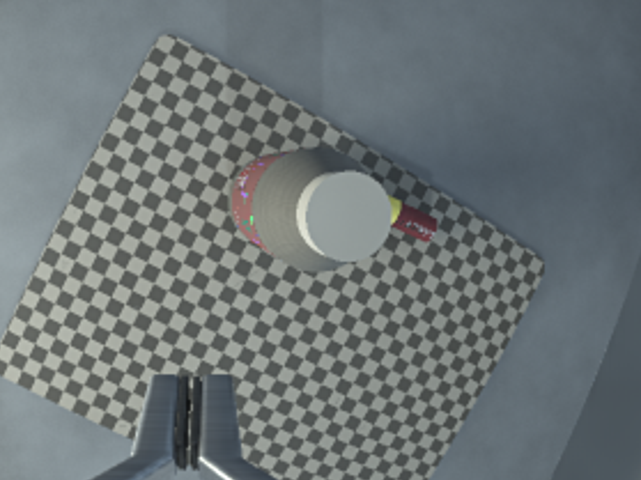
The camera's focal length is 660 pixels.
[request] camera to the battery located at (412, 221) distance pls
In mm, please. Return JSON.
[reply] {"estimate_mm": 346}
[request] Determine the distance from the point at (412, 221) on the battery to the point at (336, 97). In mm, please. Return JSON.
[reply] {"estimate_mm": 77}
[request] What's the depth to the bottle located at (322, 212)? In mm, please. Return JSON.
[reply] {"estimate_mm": 213}
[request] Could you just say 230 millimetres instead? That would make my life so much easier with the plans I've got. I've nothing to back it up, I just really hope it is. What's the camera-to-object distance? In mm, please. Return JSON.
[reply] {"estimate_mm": 213}
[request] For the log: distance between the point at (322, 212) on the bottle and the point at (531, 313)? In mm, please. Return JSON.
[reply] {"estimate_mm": 227}
